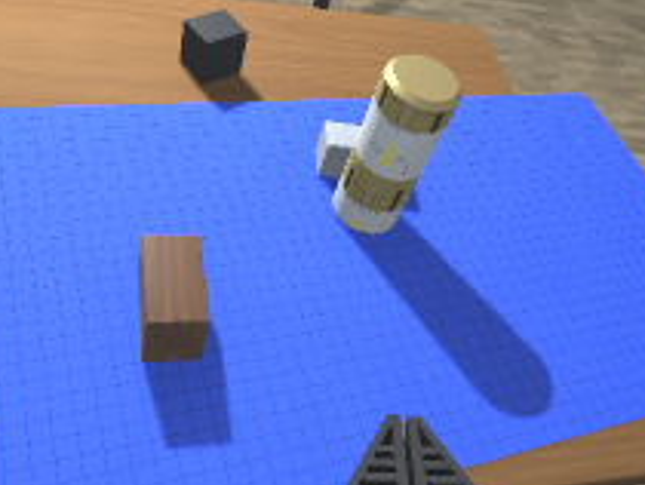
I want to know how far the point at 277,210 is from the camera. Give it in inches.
Depth: 20.1 inches.
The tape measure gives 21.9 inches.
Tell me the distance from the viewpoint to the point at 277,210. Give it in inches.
The camera is 21.9 inches from the point at 277,210.
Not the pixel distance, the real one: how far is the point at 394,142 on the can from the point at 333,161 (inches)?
4.2 inches
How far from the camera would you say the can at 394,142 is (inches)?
19 inches.
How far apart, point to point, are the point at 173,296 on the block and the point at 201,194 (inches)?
I get 5.7 inches.
